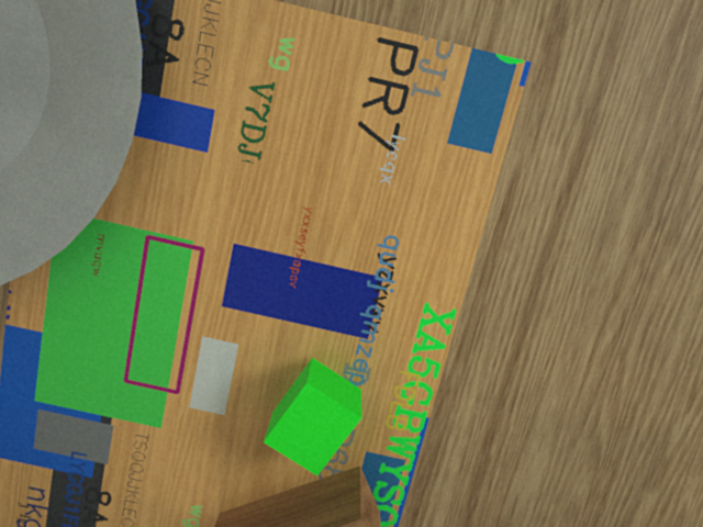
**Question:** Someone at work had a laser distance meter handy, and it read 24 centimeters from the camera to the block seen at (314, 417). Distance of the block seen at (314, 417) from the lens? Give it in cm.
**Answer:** 24 centimeters

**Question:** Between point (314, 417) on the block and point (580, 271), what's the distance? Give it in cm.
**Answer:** About 13.7 centimeters

